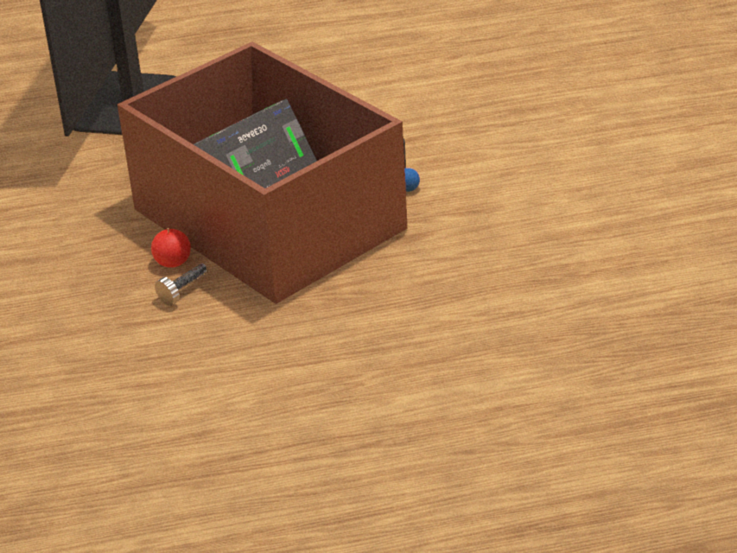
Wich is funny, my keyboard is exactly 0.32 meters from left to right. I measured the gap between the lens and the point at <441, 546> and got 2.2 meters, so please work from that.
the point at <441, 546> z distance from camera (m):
2.2
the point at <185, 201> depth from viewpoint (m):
2.7
